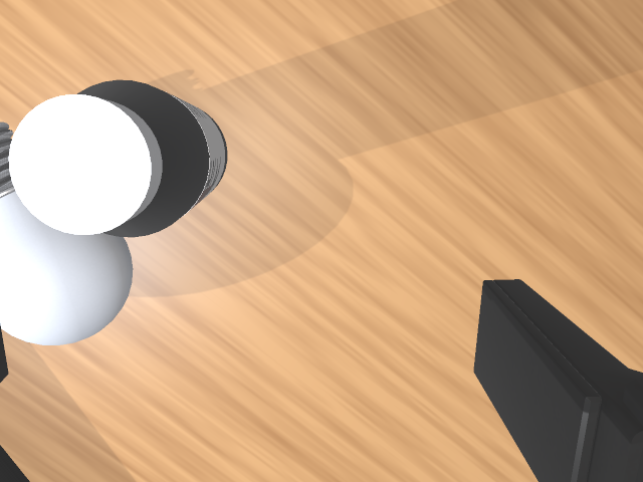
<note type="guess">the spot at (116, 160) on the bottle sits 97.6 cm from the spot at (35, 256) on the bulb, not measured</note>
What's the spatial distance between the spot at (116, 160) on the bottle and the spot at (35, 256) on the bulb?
about 9.6 cm
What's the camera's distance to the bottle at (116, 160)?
about 12.1 cm
